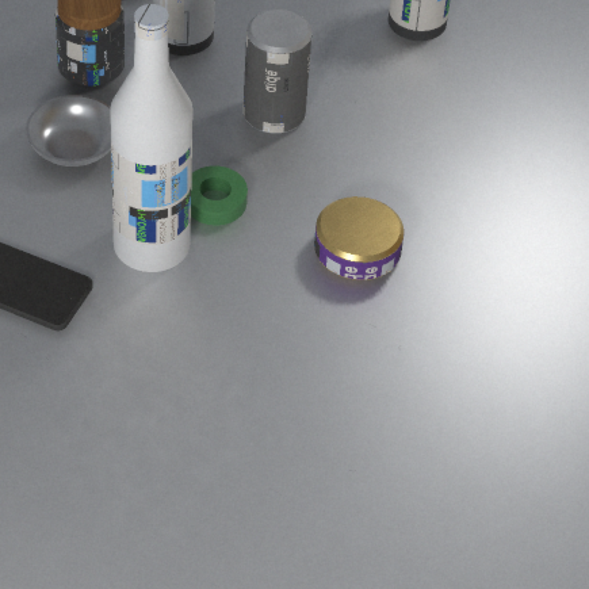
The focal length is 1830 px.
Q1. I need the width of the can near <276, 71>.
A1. about 0.06 m

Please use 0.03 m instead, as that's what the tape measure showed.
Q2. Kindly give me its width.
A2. 0.03 m

